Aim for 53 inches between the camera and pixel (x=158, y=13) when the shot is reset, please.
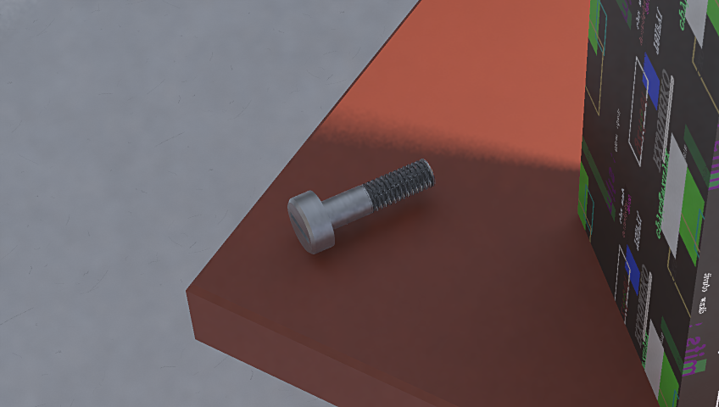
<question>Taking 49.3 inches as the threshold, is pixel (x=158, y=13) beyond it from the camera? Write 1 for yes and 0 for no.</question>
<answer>1</answer>
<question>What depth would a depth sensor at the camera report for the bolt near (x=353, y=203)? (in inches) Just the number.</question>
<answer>23.1</answer>
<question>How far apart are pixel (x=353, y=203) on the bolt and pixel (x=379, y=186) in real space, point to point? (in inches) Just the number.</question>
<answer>0.4</answer>
